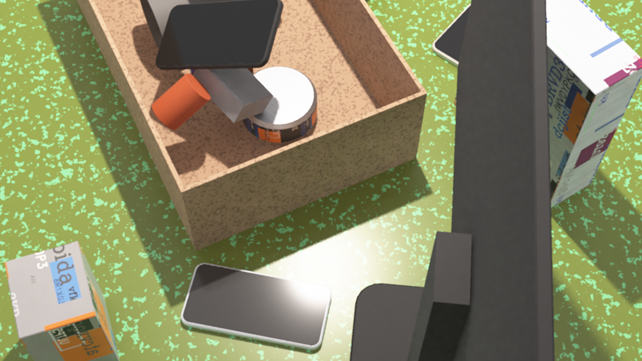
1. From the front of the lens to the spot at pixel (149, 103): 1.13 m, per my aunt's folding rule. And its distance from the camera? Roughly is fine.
1.13 m
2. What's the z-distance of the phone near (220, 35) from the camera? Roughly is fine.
1.02 m
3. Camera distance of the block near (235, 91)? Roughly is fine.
1.03 m
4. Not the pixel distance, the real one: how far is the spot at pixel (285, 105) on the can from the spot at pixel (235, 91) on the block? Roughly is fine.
0.07 m
